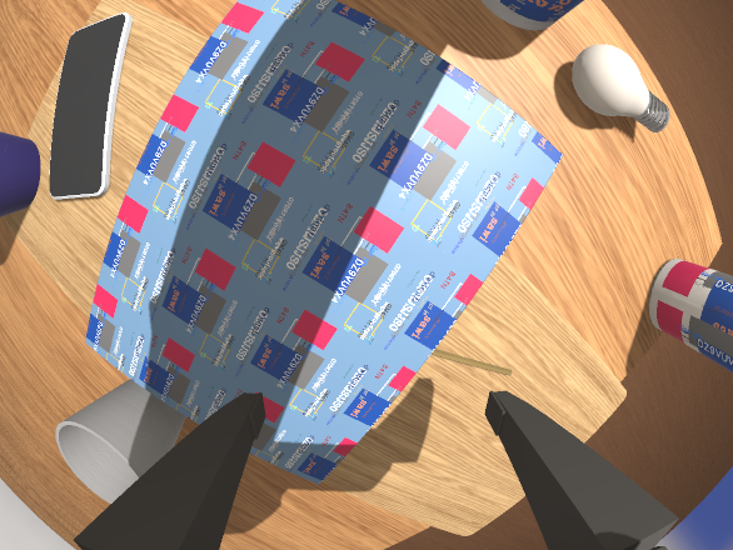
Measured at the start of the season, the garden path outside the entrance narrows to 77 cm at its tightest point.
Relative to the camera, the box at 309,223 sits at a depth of 15.1 cm.
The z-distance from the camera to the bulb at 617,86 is 13.4 cm.
